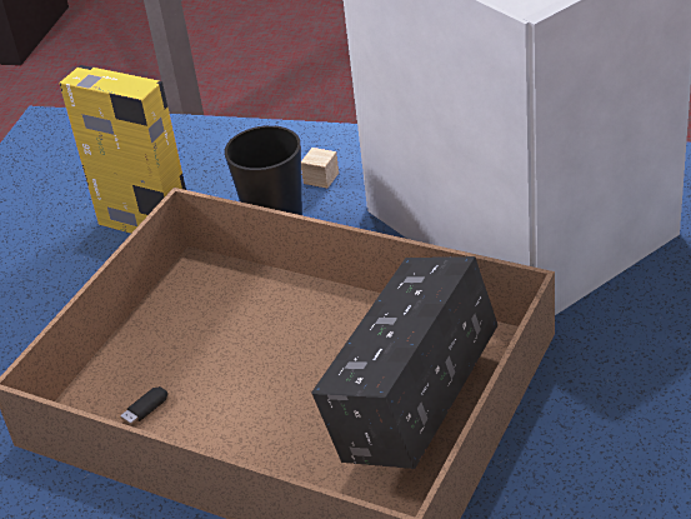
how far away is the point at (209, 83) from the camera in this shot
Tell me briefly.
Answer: That's 332.3 cm.
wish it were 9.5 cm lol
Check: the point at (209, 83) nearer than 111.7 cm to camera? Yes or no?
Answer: no
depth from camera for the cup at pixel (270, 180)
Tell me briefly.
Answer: About 126.9 cm from the camera.
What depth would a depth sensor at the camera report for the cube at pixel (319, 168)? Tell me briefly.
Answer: Depth: 139.4 cm.
